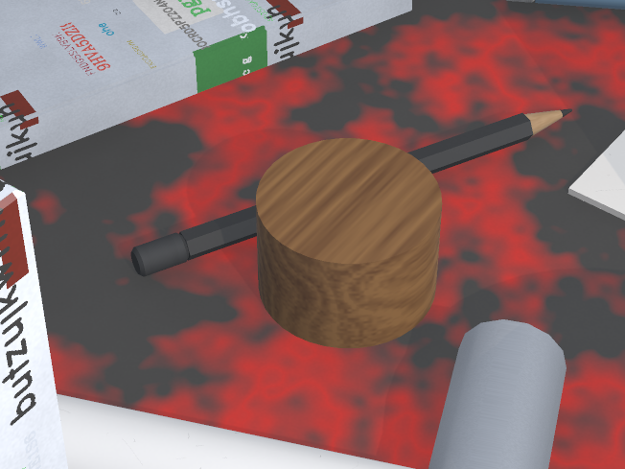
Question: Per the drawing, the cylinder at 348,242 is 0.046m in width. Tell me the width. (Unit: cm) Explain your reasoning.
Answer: Actual size ~ 4.6 cm, as given
Answer: 4.6 cm
